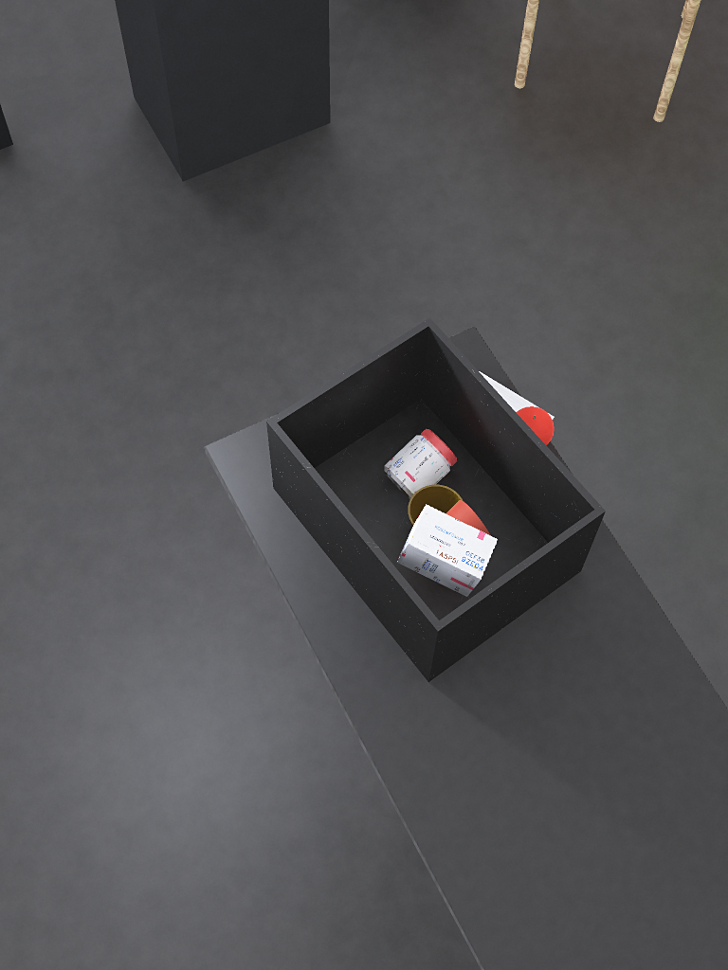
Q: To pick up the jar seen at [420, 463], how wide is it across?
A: 0.1 m
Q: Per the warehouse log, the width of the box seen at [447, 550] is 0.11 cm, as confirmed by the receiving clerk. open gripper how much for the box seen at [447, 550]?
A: That 0.11 cm doesn't fit this picture. I'd estimate 0.11 m.
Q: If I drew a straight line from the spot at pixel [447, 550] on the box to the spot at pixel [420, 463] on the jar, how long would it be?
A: 0.23 m
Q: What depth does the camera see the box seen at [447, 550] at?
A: 1.89 m
